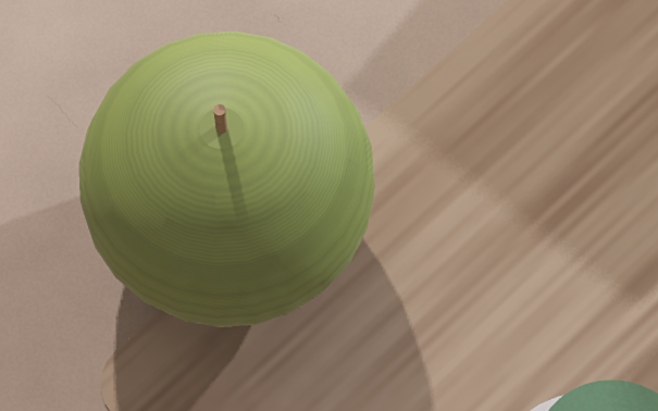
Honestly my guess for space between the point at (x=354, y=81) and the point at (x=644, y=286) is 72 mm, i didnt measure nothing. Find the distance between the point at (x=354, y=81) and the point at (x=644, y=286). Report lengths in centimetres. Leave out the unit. 8.5
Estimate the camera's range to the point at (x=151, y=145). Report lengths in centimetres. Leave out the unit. 54.1
